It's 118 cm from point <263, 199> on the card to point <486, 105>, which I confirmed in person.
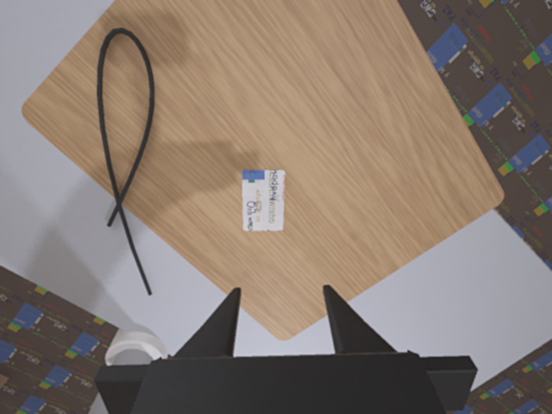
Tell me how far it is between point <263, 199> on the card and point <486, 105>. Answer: The stated value is 118 cm.
